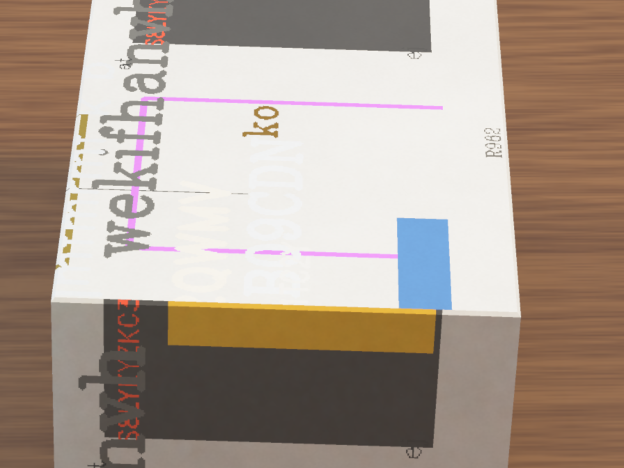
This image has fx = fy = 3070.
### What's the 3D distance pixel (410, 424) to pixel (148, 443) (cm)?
5.9

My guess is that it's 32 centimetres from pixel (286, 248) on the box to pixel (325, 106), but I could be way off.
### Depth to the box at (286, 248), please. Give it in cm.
68.8

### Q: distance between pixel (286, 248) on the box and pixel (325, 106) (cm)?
6.1

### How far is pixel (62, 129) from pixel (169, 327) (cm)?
19.1

